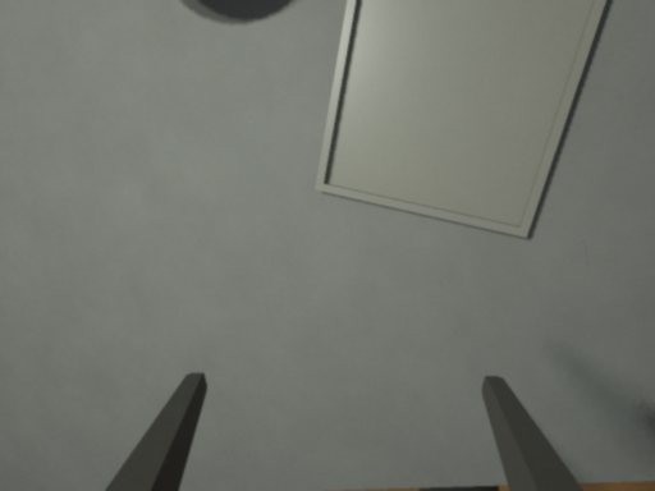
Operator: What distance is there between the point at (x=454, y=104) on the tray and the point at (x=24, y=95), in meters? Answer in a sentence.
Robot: My estimate is 0.448m.
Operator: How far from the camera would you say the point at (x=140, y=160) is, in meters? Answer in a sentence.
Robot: That's 0.426m.
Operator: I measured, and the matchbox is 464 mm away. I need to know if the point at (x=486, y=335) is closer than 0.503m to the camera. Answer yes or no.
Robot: yes
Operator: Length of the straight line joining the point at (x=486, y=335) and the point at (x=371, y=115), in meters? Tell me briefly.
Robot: Looks like 0.223m.
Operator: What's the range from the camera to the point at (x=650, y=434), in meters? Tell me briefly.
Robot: 0.358m.
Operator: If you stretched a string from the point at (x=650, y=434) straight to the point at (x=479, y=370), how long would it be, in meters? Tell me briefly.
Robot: About 0.15m, straight-line.
